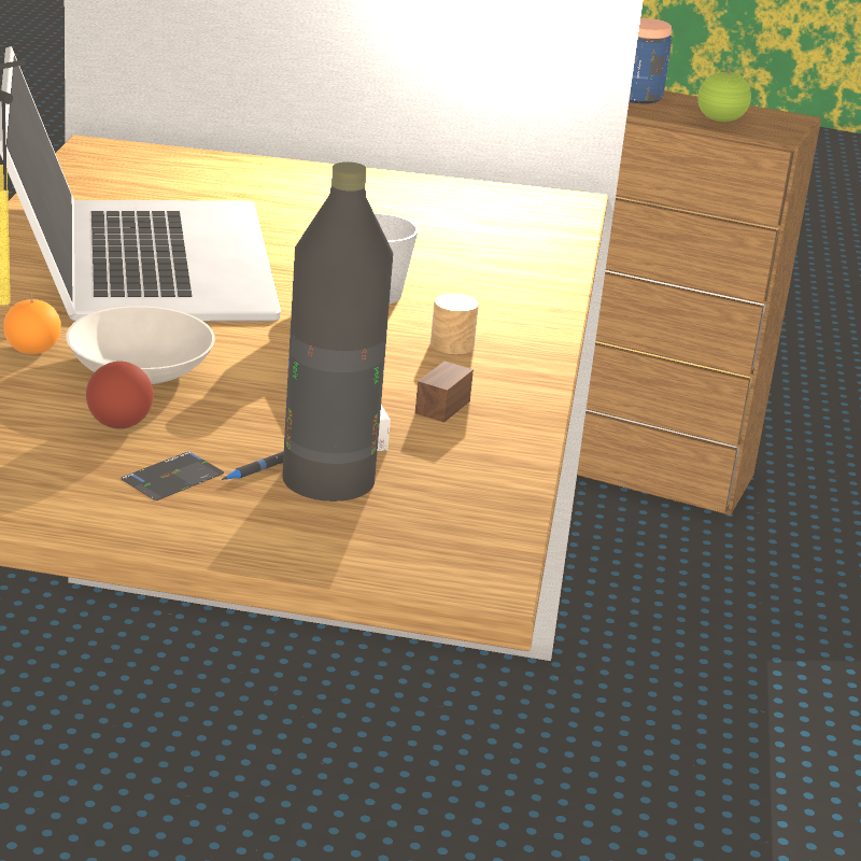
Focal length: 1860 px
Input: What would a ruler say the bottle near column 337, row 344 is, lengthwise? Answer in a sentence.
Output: The span of the bottle near column 337, row 344 along its longest direction is 1 foot.
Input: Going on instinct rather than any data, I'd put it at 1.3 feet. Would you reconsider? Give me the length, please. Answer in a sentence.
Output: The span of the bottle near column 337, row 344 along its longest direction is 1 foot.
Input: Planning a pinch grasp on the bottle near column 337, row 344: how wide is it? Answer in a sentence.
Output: The bottle near column 337, row 344 measures 0.3 feet across.
